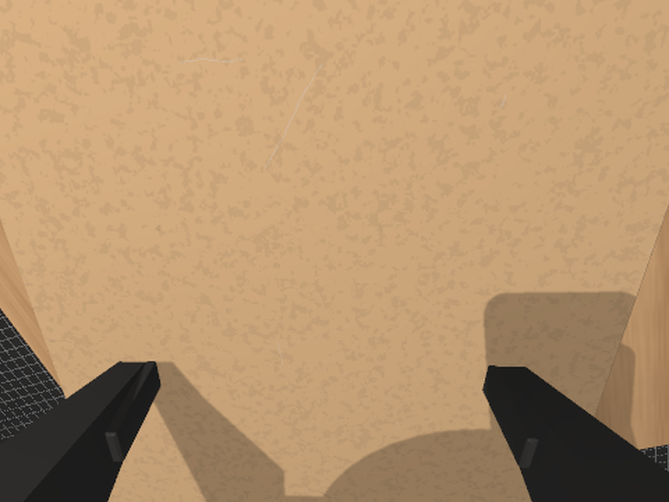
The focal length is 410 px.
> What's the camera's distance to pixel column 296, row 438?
0.109 m
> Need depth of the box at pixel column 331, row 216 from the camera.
0.083 m
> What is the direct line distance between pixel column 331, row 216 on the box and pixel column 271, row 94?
0.026 m
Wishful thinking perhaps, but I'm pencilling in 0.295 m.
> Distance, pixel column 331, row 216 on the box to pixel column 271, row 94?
0.026 m
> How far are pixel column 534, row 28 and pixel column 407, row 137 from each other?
0.026 m
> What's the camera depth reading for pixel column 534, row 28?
0.069 m
